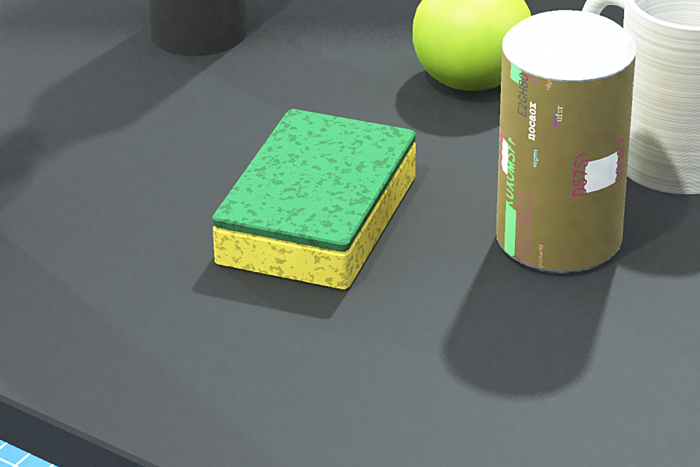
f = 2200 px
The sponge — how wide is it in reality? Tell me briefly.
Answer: Something like 85 mm.
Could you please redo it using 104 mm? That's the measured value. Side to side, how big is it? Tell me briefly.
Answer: According to the information above, 104 mm.
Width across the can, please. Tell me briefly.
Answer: 79 mm wide.
